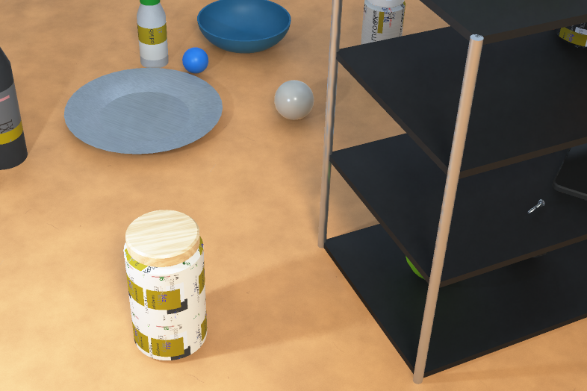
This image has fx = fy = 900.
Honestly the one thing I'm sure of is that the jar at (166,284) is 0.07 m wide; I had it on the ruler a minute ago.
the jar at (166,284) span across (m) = 0.07
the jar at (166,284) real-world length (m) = 0.148
